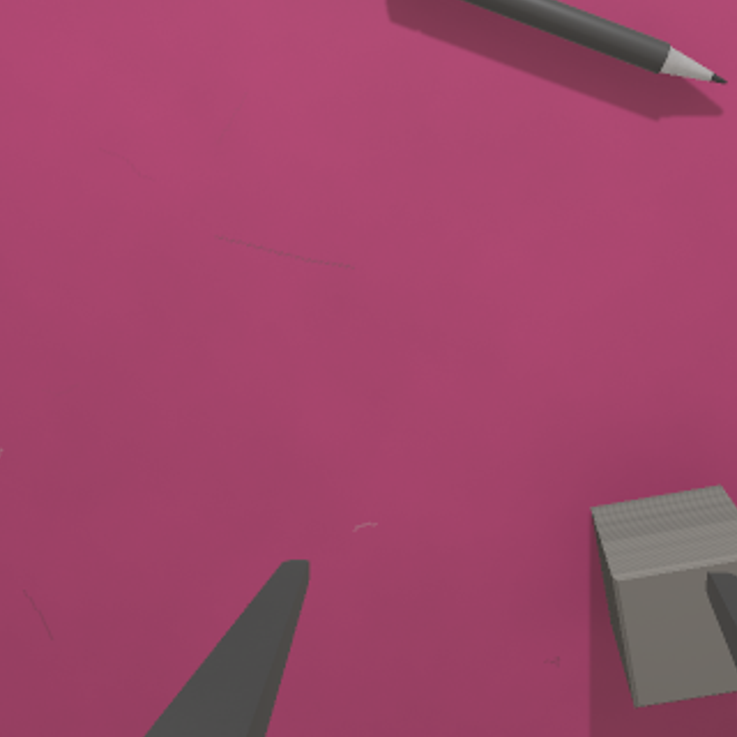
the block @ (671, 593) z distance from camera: 197mm
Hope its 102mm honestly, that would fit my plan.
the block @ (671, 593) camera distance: 197mm
